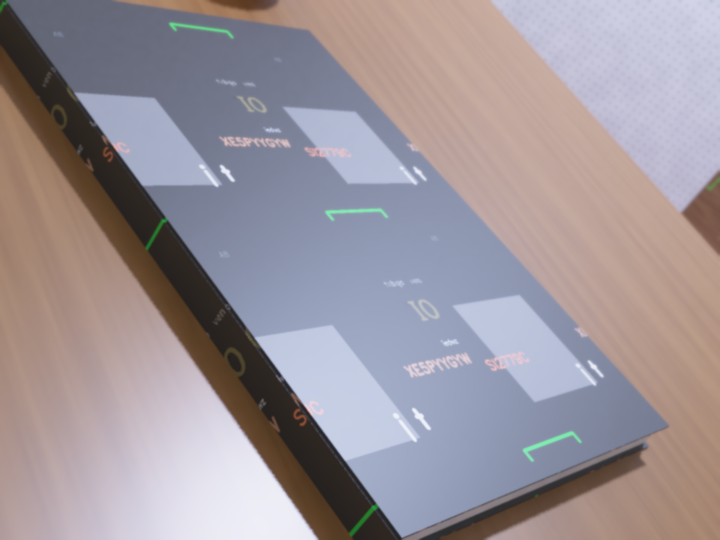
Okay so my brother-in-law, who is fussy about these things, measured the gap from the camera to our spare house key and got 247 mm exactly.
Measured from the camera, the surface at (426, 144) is 516 mm away.
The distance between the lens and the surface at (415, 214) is 424 mm.
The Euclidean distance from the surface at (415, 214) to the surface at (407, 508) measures 158 mm.
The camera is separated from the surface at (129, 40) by 405 mm.
